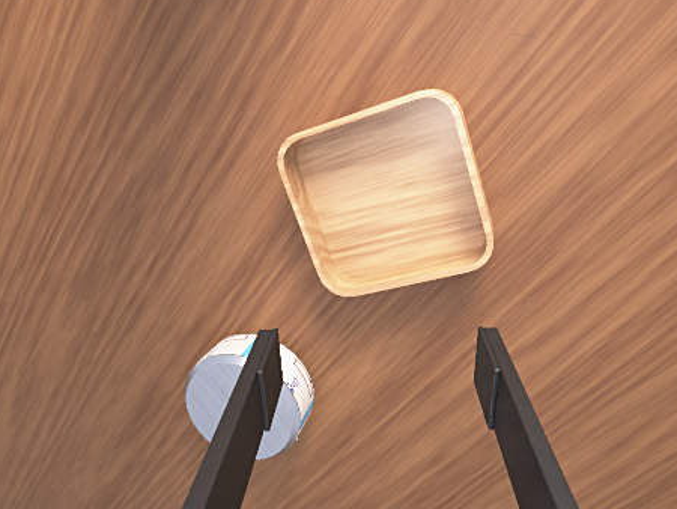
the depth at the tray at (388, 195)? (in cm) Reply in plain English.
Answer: The camera is separated from the tray at (388, 195) by 26.3 cm.
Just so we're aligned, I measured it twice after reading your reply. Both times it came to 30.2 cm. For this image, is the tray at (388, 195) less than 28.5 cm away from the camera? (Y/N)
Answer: N.
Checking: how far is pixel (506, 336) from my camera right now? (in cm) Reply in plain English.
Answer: Pixel (506, 336) has a depth from the camera of 31.6 cm.
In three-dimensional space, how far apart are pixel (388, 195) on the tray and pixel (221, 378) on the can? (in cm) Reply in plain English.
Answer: The vector from pixel (388, 195) on the tray to pixel (221, 378) on the can has a length of 18.6 cm.
